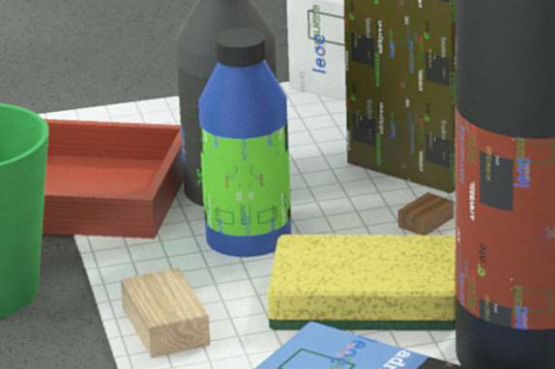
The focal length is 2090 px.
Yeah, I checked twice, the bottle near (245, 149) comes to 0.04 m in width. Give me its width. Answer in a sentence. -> The width of the bottle near (245, 149) is 0.04 m.
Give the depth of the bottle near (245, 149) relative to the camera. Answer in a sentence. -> Along the camera's viewing axis, the bottle near (245, 149) is 0.96 m out.
